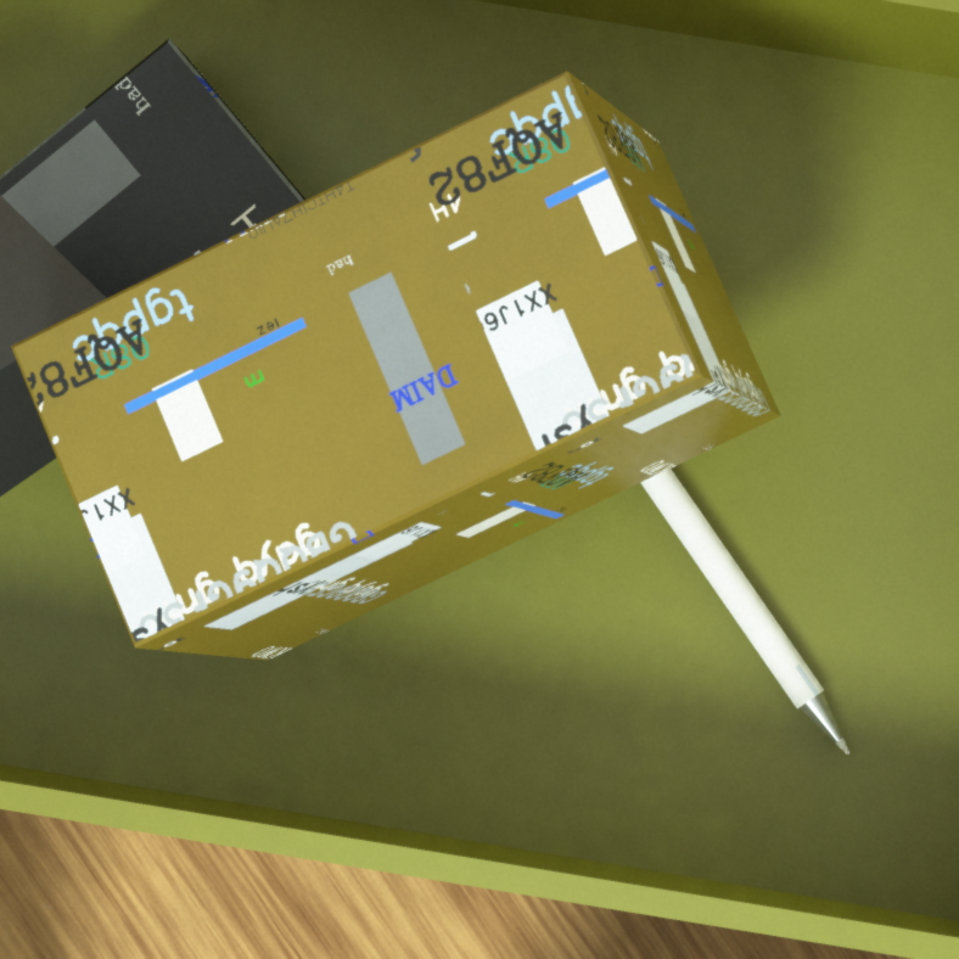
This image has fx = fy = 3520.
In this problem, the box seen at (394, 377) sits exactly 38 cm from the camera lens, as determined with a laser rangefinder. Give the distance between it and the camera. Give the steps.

Distance from the camera ≈ 38.0 cm (as stated)
No estimate is needed, so the answer is 38.0 cm.
